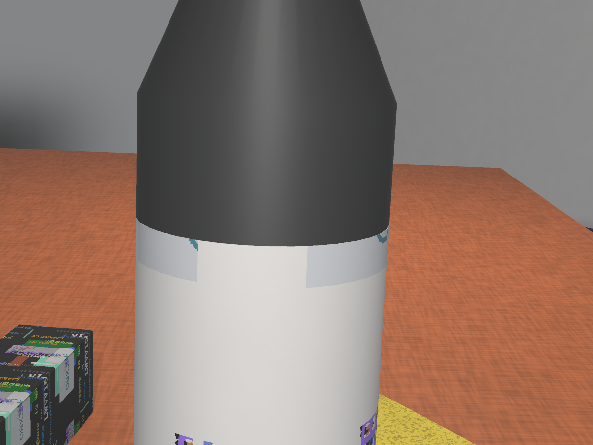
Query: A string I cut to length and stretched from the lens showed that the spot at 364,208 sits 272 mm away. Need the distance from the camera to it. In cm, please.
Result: 27.2 cm.
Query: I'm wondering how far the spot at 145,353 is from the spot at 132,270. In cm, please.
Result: 52.1 cm.
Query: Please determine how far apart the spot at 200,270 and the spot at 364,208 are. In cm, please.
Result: 4.8 cm.
